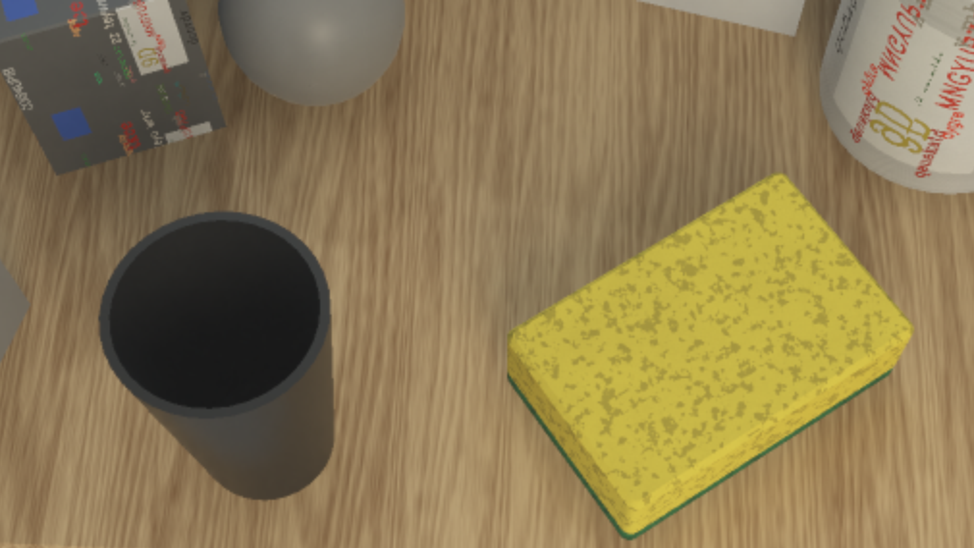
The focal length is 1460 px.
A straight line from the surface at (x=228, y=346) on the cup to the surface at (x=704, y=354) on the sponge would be 6.2 in long.
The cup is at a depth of 19 in.
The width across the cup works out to 2.5 in.
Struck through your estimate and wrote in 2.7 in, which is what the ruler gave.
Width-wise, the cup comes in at 2.7 in.
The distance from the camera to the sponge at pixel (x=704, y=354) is 20.2 in.
